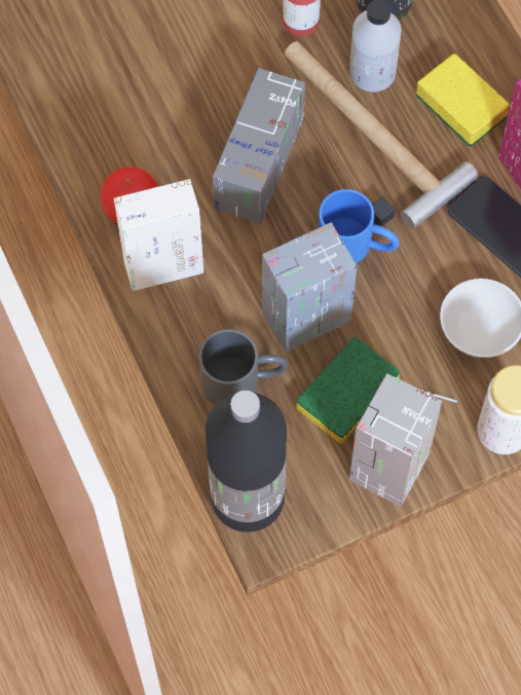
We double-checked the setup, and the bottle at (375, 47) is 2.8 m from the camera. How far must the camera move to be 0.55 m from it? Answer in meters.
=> 2.25 m
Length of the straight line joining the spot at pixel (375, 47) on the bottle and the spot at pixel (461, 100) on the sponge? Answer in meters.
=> 0.17 m
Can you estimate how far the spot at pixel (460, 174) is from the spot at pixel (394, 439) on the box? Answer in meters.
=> 0.55 m
